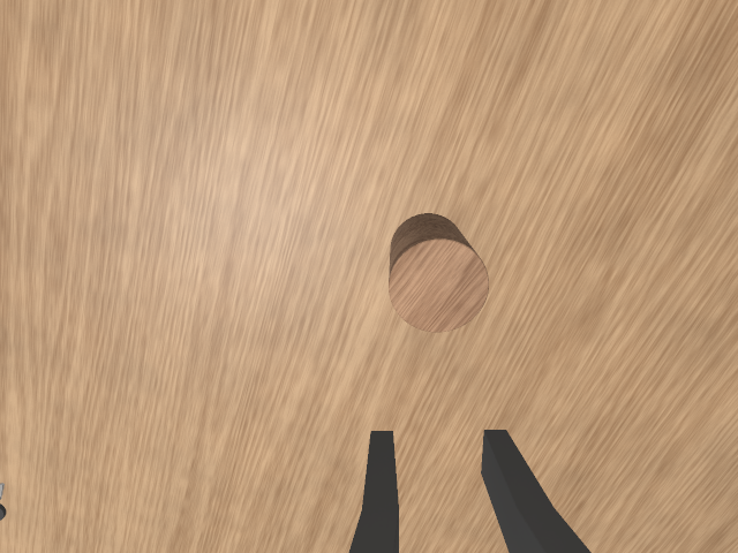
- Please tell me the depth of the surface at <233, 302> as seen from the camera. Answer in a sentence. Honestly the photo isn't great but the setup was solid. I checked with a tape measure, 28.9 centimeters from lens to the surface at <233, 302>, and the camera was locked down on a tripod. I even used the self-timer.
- The depth of the surface at <233, 302> is 28.9 centimeters.
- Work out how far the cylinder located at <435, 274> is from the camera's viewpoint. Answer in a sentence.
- The distance from the camera to the cylinder located at <435, 274> is 19.4 centimeters.
